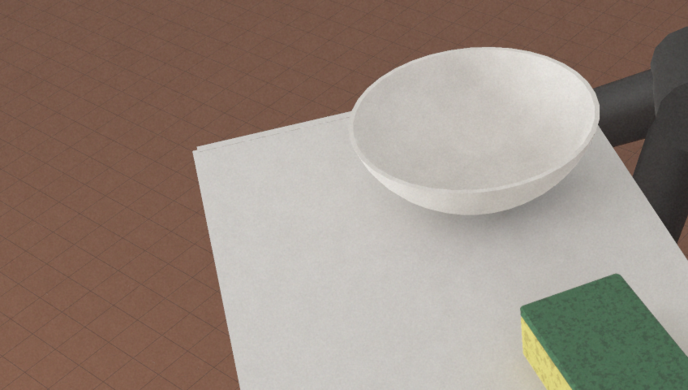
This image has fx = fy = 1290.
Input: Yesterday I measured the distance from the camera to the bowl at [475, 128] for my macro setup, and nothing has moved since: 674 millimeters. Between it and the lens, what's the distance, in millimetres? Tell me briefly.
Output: I'll go with the given 674 millimeters.
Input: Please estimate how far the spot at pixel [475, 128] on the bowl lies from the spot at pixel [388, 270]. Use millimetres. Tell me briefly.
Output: It comes to 110 millimeters.
